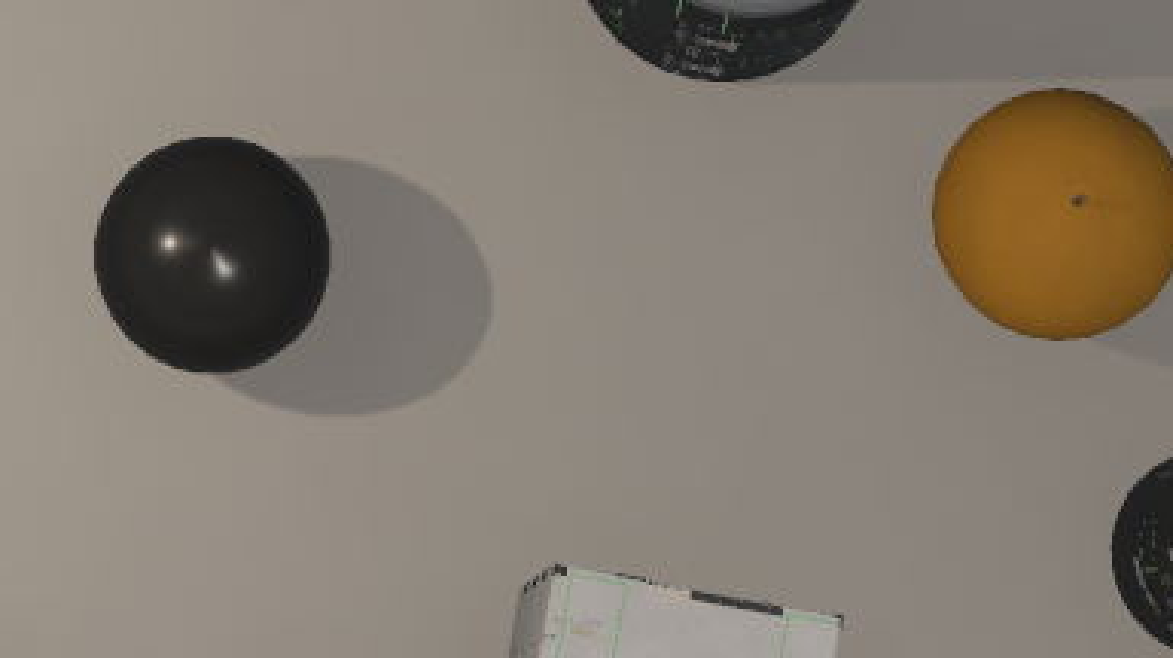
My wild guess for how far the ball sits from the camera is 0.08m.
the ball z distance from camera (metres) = 1.37
